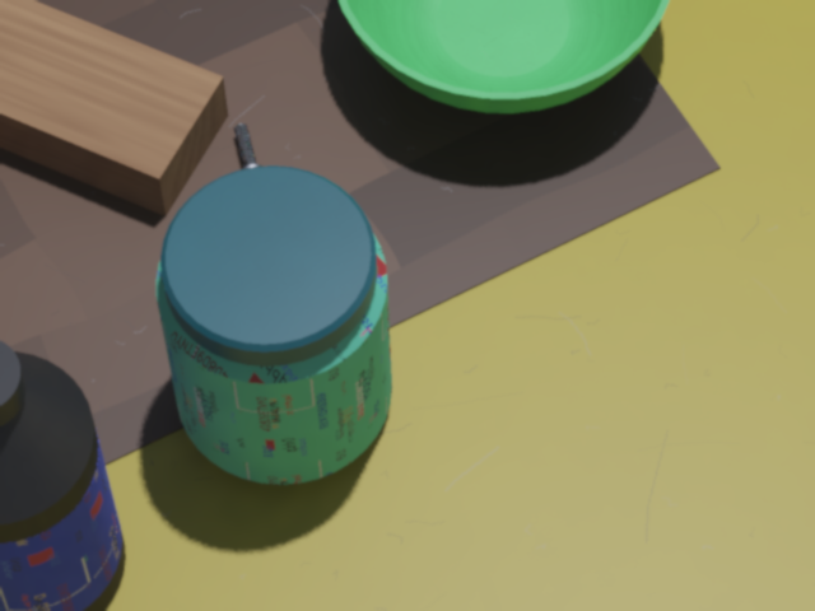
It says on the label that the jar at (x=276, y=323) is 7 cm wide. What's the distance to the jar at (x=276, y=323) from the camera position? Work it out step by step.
Physical span ≈ 7.0 cm (from the question)
Edges: (163, 333), (389, 316)
Apparent span = sqrt((389 - 163)^2 + (333 - 316)^2) = 227 px
Focal length ≈ 2780 px
Distance from the camera = focal length * physical span / apparent span = 2780 * 7.0 / 227 = 85.7 cm
